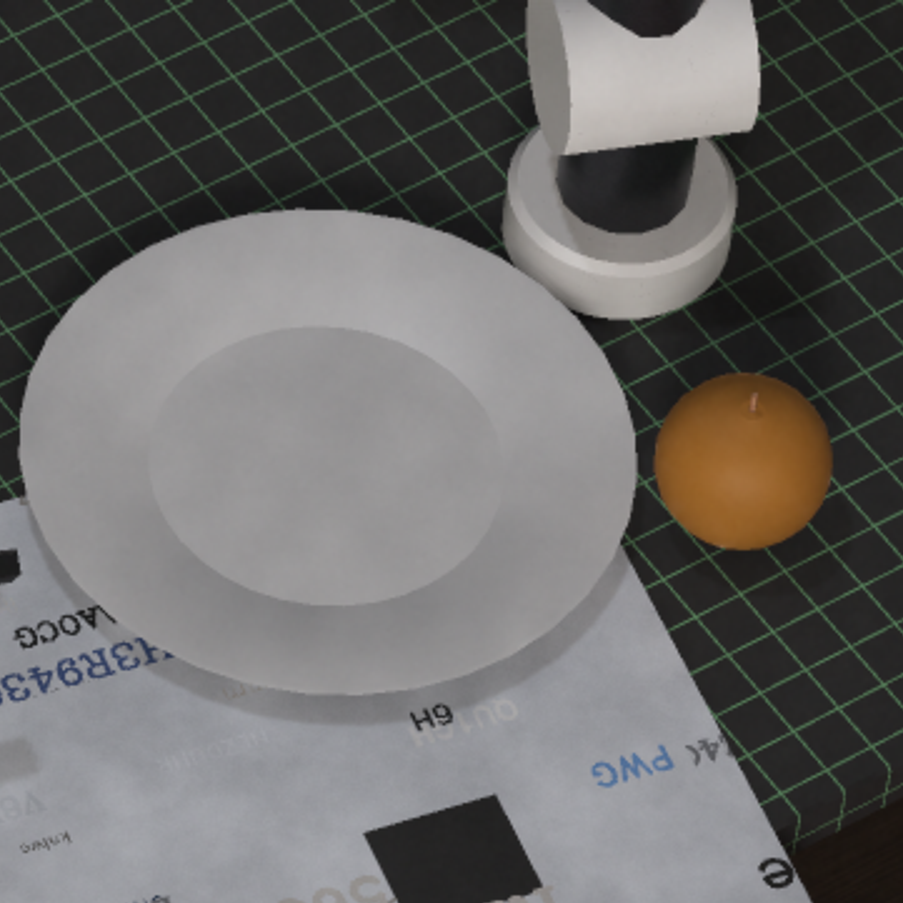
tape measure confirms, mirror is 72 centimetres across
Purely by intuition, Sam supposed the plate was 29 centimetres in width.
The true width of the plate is 25 centimetres.
